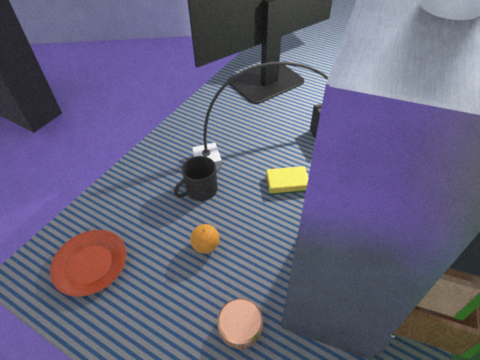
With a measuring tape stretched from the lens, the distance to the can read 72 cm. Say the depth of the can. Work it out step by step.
Depth ≈ 72.0 cm, as given
No estimate is needed, so the answer is 72.0 cm.
